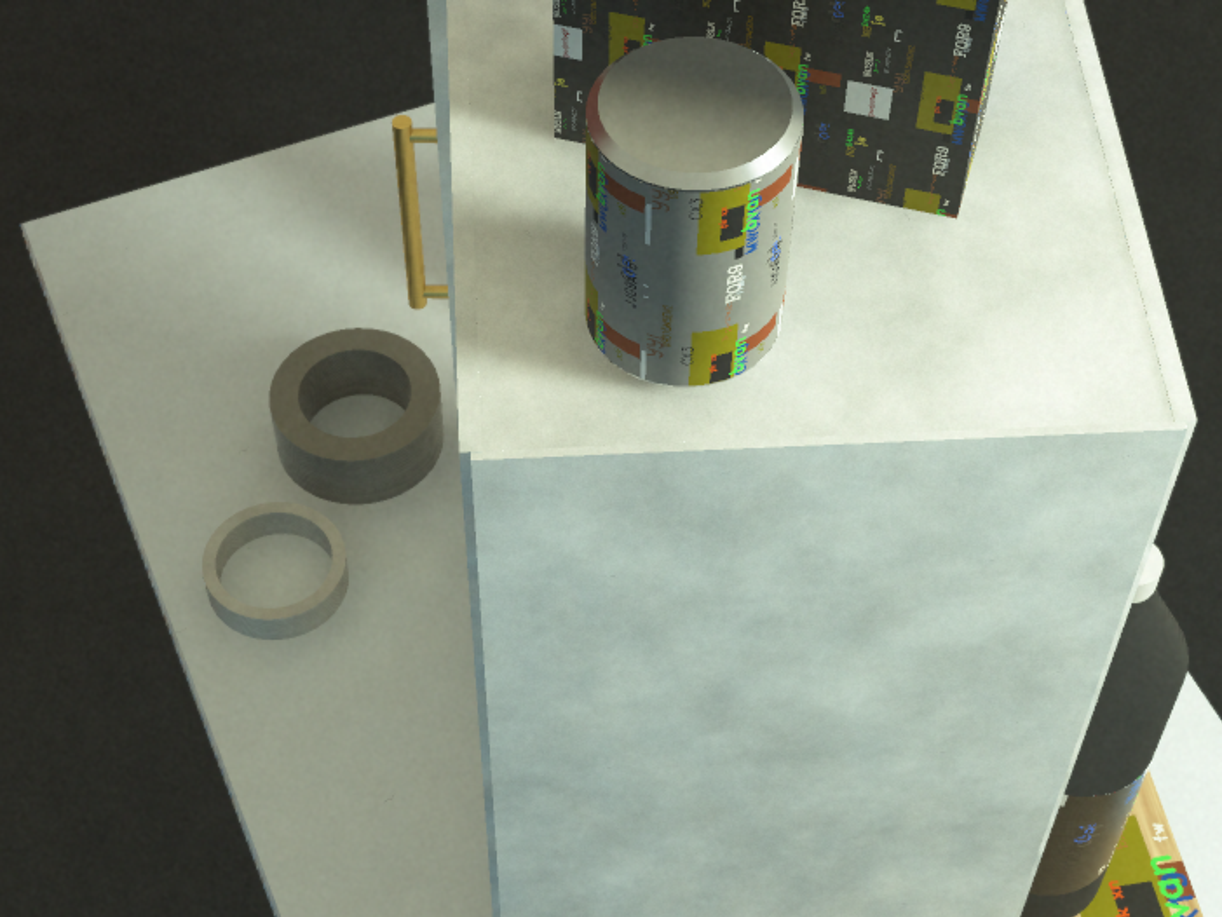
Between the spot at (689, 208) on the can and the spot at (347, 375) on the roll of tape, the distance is 81.5 cm.
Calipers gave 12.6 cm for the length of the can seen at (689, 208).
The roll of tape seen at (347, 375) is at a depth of 155.7 cm.
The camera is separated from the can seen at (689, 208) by 75.5 cm.
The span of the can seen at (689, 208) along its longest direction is 12.6 cm.
